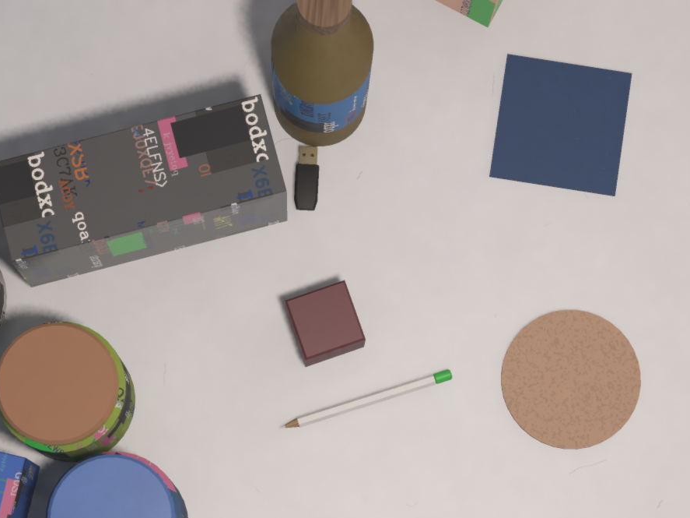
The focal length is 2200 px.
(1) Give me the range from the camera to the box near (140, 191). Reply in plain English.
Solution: Approximately 1.3 m.
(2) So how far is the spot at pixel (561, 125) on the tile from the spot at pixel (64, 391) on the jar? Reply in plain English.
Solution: Roughly 0.37 m.
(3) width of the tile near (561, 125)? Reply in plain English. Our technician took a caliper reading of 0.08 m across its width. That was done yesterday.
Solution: 0.08 m, going by the figure you gave.
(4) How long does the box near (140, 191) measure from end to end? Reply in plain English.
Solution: 0.16 m end to end.
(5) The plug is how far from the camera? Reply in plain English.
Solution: 1.37 m from the camera.
